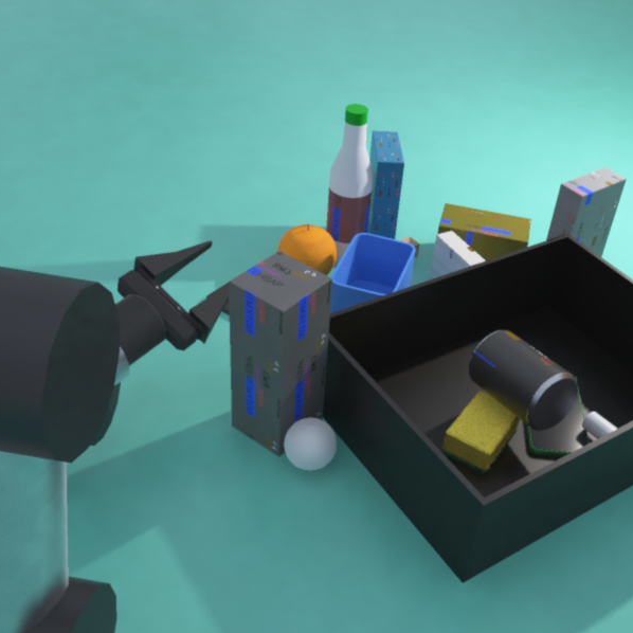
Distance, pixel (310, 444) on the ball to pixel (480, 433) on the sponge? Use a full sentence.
From pixel (310, 444) on the ball to pixel (480, 433) on the sponge it is 192 mm.
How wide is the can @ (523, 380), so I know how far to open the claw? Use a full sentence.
Width-wise, the can @ (523, 380) comes in at 70 mm.
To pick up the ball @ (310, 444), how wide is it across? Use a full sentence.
The physical width of the ball @ (310, 444) comes out to 54 mm.
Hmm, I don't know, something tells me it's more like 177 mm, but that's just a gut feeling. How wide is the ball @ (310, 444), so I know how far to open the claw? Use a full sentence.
For the ball @ (310, 444), the width is 54 mm.
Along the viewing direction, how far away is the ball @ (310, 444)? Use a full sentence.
The ball @ (310, 444) sits 890 mm from the camera.
